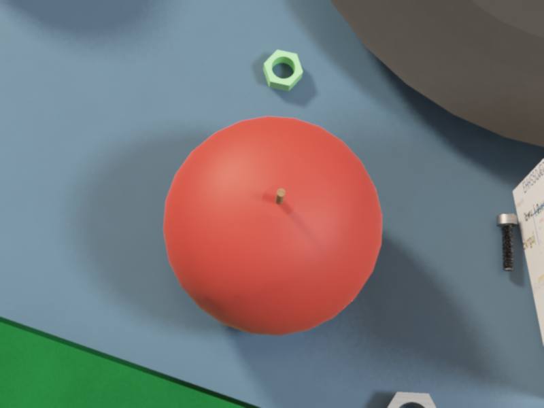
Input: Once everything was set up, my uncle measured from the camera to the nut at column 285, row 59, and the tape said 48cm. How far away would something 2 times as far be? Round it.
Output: Going by the figure you gave, it's 96cm.
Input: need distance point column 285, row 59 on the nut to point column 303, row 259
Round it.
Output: Straight line: 11cm.
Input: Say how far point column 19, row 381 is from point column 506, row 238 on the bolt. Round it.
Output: Straight line: 18cm.
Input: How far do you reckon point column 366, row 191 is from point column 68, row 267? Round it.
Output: Straight line: 12cm.
